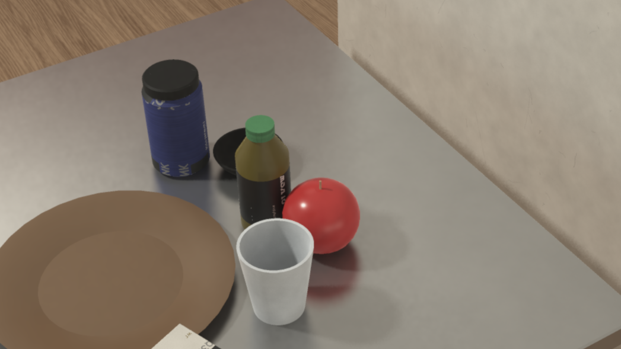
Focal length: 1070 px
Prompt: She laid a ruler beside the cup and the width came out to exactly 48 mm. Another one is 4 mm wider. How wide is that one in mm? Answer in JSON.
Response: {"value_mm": 52}

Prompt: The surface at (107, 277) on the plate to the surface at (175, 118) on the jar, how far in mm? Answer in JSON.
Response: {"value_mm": 138}

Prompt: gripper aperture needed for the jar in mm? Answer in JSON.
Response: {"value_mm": 48}

